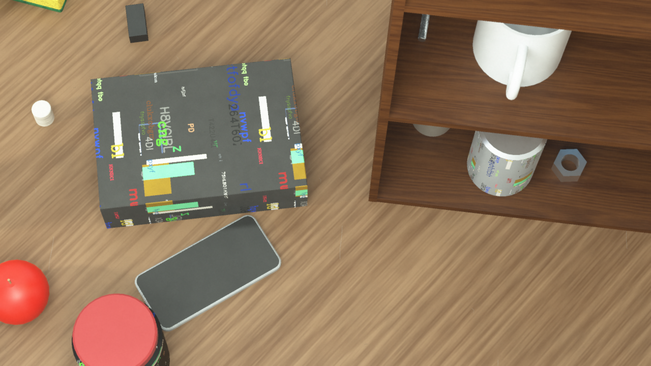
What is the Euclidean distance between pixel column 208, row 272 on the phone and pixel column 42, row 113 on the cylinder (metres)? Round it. roughly 0.3 metres
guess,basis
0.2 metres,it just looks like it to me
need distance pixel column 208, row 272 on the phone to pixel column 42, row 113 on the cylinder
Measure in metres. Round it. Around 0.3 metres.
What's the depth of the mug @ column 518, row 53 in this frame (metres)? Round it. The depth is 1.3 metres.
